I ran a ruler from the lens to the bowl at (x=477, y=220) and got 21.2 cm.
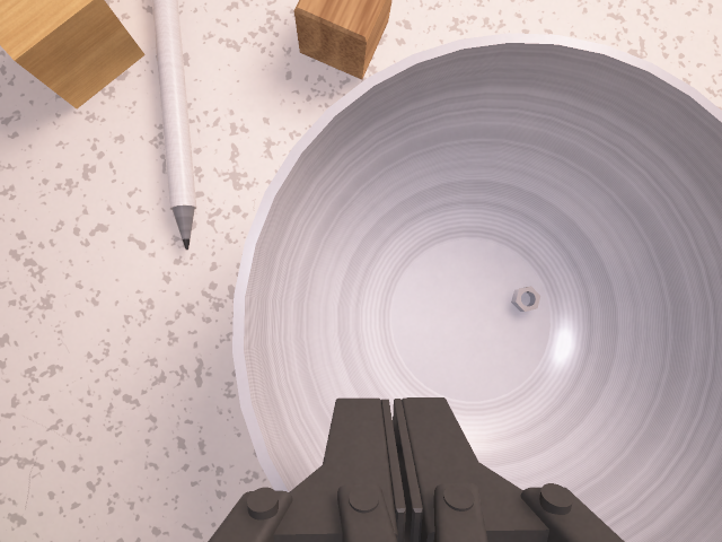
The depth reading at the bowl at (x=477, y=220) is 21.2 cm.
